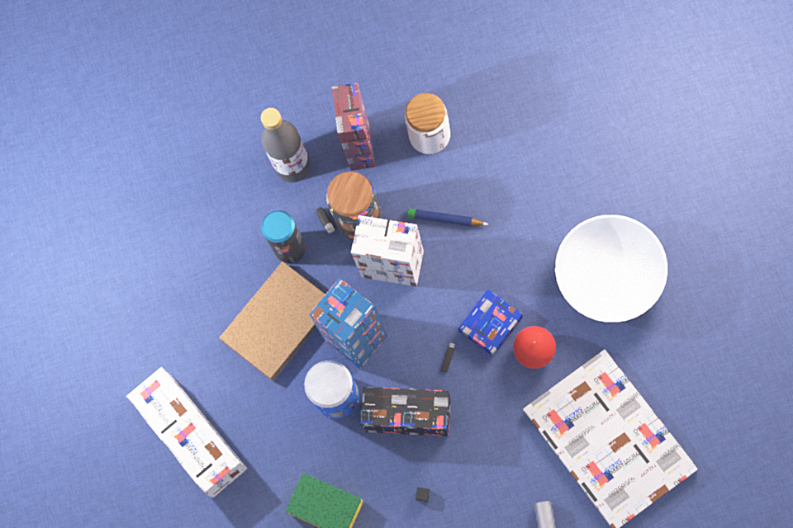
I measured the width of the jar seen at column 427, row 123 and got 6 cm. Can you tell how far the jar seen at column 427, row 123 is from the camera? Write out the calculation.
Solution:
Physical size ≈ 6.0 cm, as given
Opposite edges: (407, 127), (447, 119)
Size in pixels = √((447 - 407)² + (127 - 119)²) = 41 px
Focal length ≈ 1560 px
Distance from the camera = focal length · physical size / size in pixels = 1560 · 6.0 / 41 = 228.3 cm
